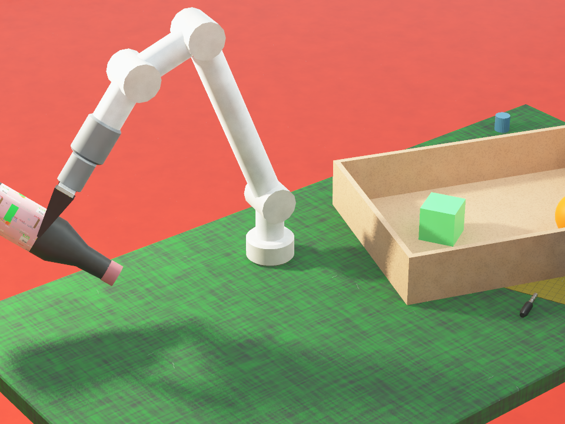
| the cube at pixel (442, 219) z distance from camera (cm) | 218 |
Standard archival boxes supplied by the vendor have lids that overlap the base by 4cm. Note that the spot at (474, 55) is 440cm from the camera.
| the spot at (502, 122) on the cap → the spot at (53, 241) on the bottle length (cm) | 89 |
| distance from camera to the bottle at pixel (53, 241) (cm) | 196 |
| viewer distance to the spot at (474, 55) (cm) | 440 |
